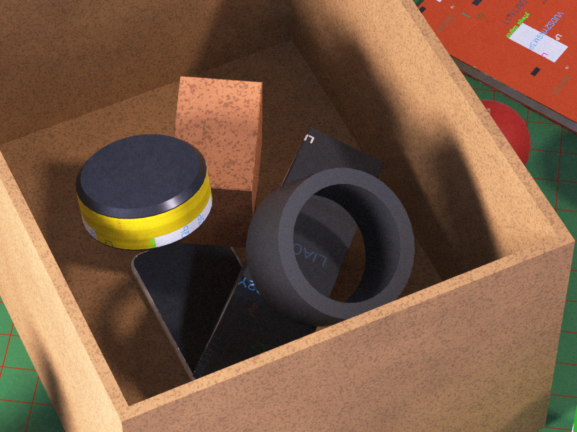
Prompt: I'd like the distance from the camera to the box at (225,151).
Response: 1.5 meters.

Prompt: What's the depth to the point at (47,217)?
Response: 1.66 meters.

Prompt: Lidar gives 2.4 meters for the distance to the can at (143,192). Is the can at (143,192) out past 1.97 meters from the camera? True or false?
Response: True.

